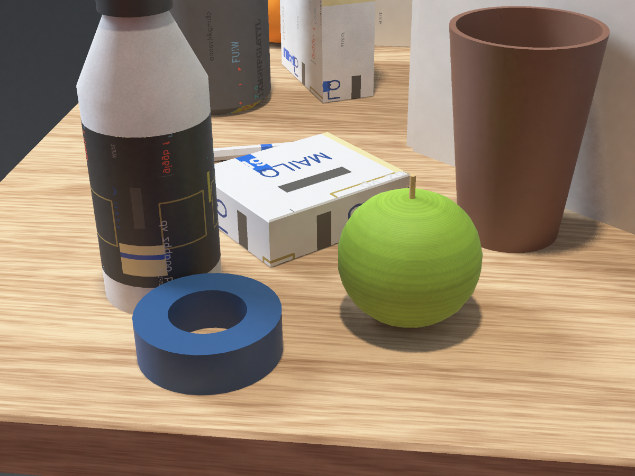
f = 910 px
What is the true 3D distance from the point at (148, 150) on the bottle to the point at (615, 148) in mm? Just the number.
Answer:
234
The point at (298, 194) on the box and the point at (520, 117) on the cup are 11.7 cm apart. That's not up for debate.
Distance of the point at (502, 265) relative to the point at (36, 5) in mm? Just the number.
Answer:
4440
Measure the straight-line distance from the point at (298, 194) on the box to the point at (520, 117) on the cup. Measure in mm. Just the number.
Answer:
117
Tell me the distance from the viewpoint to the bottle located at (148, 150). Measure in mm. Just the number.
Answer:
375
